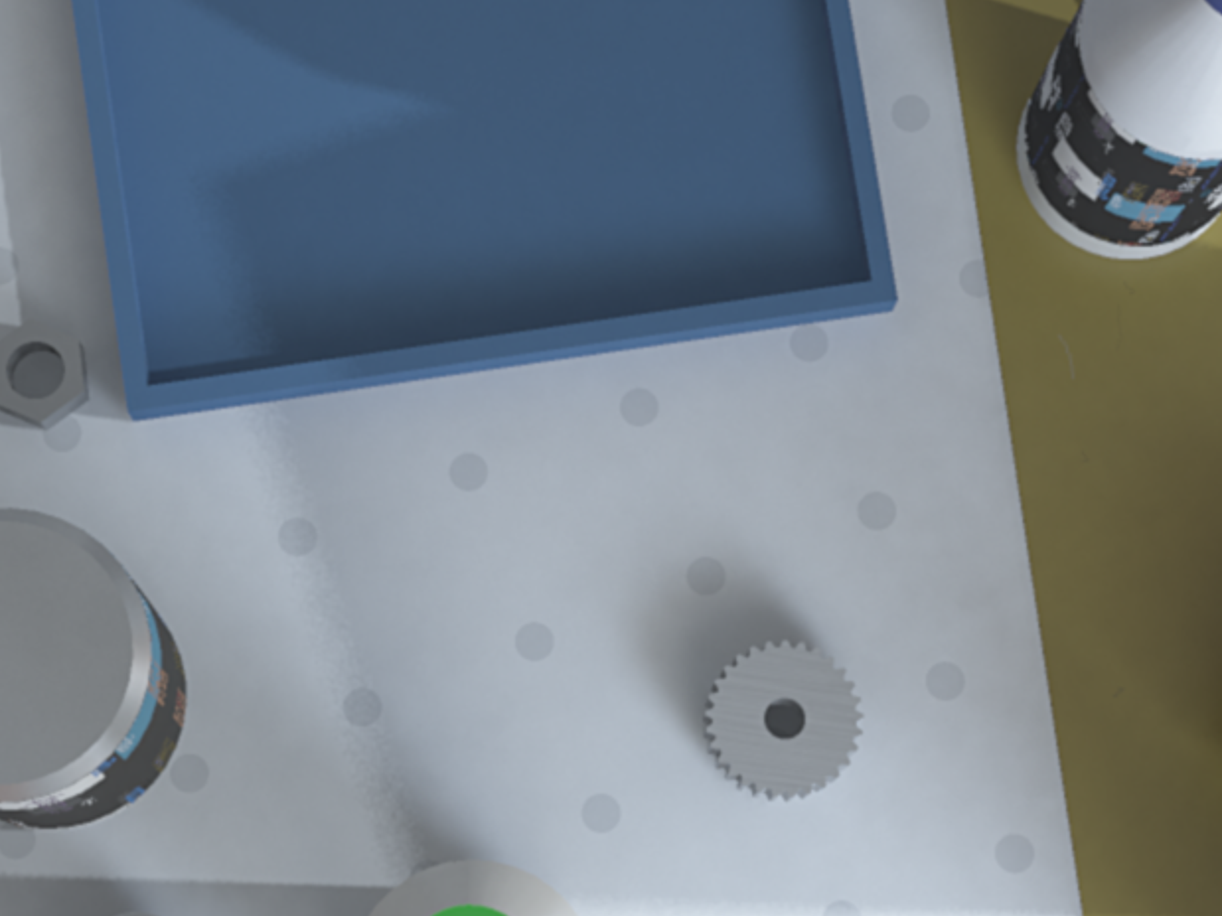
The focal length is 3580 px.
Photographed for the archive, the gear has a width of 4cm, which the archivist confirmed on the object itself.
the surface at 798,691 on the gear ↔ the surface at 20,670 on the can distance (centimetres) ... 21
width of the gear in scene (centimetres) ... 4
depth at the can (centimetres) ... 83
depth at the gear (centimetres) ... 92
